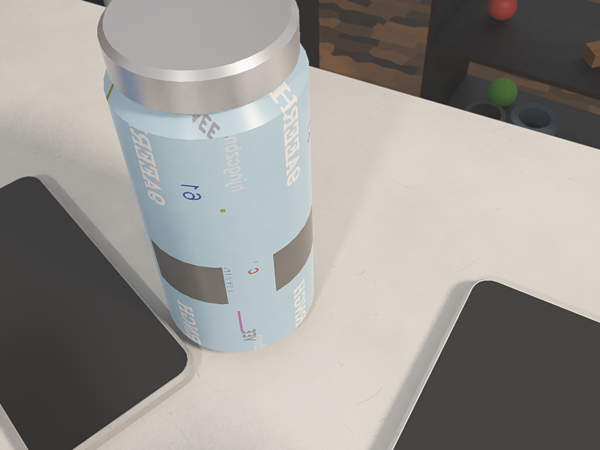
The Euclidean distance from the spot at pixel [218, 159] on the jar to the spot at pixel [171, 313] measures 10.5 centimetres.
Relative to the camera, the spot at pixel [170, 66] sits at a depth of 18.6 centimetres.
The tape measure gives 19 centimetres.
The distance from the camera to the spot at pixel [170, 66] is 19 centimetres.
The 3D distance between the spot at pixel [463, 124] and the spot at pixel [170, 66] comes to 23 centimetres.
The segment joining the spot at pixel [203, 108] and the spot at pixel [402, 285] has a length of 15.2 centimetres.
